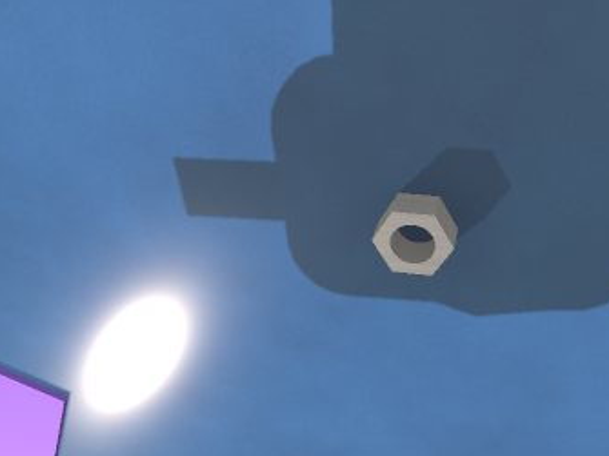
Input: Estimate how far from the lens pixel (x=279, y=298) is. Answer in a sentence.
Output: Pixel (x=279, y=298) sits about 20.7 centimetres away.
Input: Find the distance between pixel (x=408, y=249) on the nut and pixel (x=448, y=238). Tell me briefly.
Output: approx 1.5 centimetres
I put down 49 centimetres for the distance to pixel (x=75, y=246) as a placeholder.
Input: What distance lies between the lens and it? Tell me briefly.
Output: About 22 centimetres.
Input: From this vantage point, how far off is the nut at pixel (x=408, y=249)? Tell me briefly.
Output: Approximately 17.7 centimetres.
